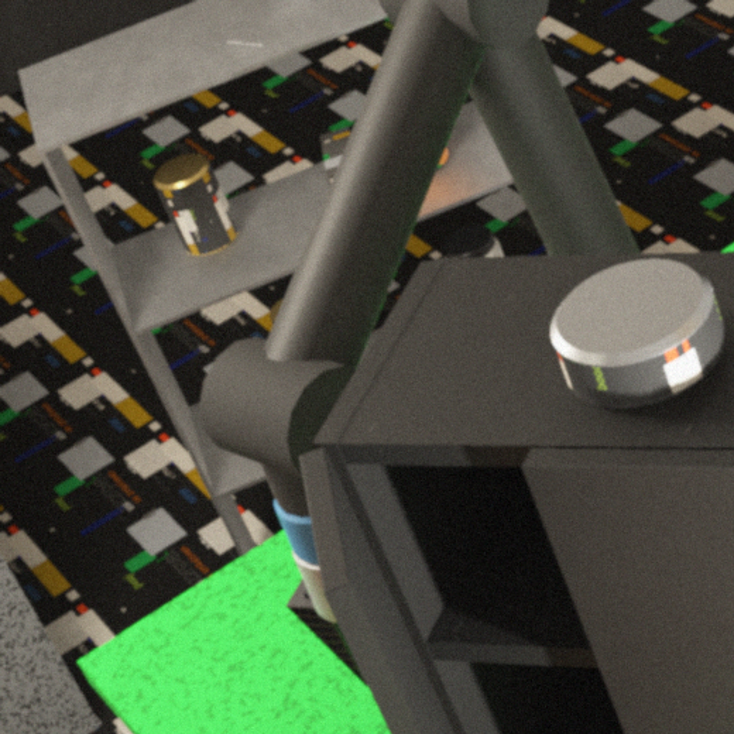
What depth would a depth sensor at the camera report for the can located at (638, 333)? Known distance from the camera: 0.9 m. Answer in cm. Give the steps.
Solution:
Depth ≈ 90.0 cm (from the question)
No estimate is needed, so the answer is 90.0 cm.
